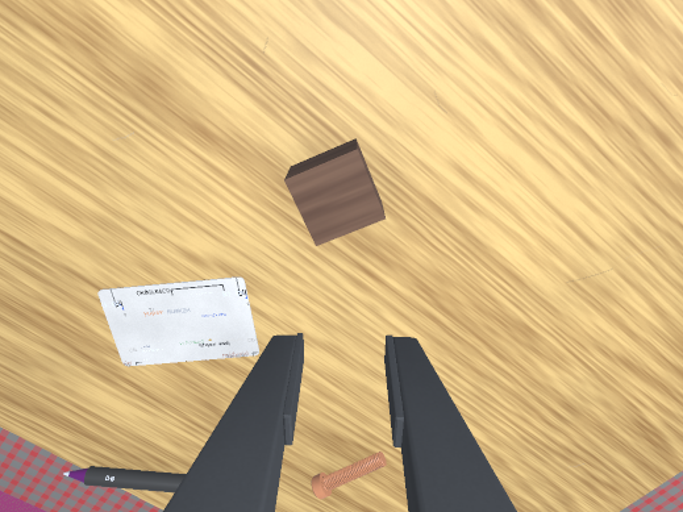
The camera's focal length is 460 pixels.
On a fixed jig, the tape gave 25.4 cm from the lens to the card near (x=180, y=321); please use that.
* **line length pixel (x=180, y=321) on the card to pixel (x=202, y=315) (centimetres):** 1.3
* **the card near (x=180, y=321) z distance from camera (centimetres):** 25.4
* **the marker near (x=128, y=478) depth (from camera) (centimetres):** 29.1
